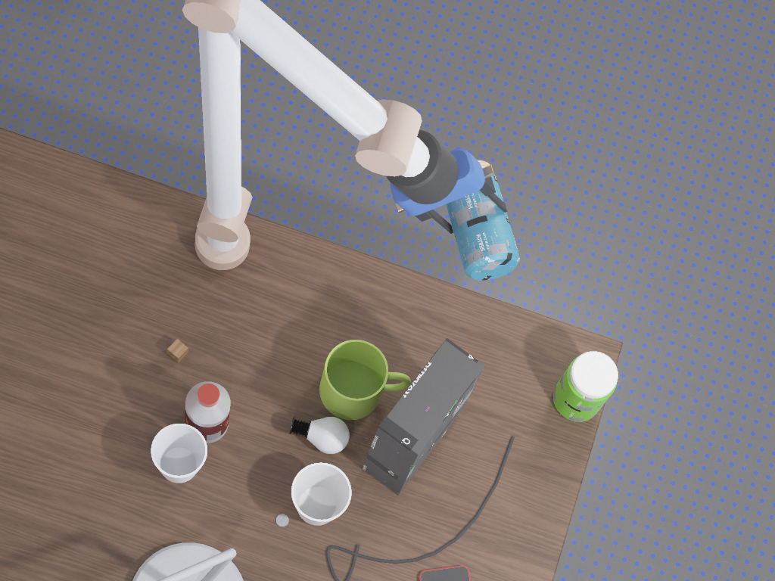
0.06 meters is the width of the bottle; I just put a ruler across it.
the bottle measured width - 0.06 meters
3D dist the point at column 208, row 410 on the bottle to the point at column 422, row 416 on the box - 0.31 meters
